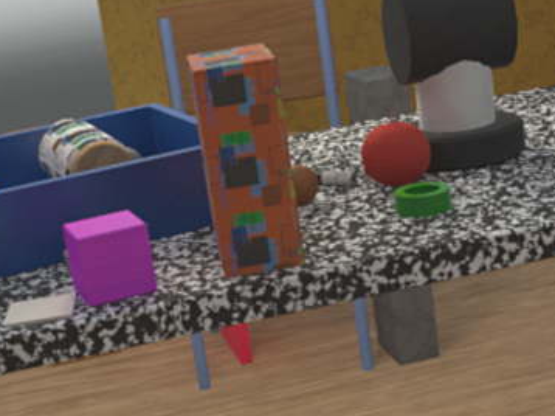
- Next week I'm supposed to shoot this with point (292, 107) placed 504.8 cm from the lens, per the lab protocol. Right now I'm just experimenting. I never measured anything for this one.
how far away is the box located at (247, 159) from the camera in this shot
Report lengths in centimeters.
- 99.2 cm
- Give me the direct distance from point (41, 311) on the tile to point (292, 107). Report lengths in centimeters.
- 472.7 cm
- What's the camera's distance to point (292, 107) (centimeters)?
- 567.9 cm
